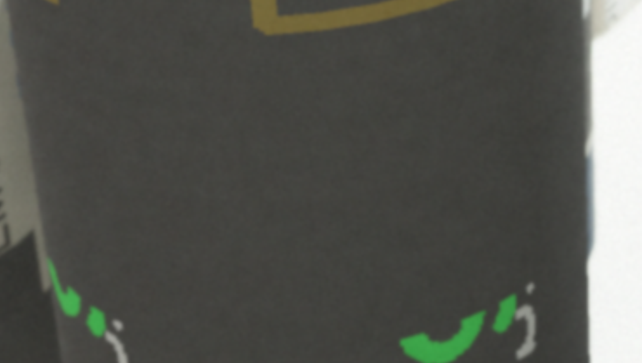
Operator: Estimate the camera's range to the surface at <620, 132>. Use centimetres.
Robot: approx. 42.7 cm
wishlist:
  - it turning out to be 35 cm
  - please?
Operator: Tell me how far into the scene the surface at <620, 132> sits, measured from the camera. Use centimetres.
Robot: approx. 42.7 cm
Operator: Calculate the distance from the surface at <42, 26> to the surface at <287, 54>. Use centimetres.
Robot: approx. 3 cm
